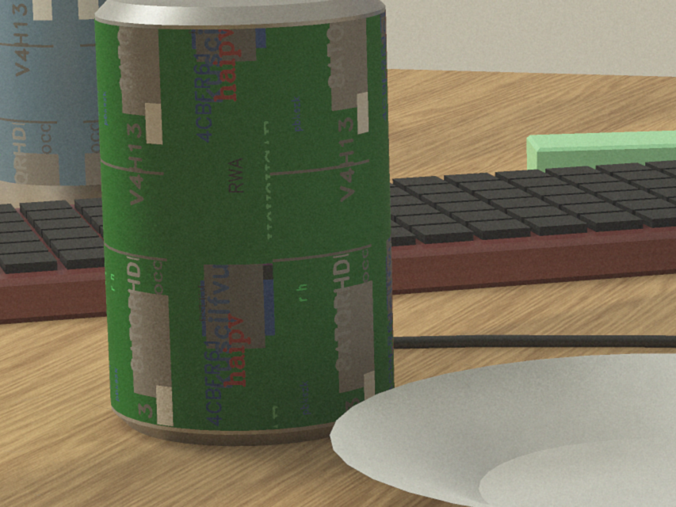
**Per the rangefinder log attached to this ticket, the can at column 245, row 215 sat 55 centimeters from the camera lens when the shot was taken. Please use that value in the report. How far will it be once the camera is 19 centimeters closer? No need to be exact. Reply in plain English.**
That comes to 36 centimeters.

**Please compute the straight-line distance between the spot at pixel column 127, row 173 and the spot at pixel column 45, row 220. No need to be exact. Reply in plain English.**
I get 19 centimeters.

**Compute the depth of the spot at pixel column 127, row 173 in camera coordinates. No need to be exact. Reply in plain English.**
Depth: 56 centimeters.

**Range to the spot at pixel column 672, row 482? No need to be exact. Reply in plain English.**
The camera is 52 centimeters from the spot at pixel column 672, row 482.

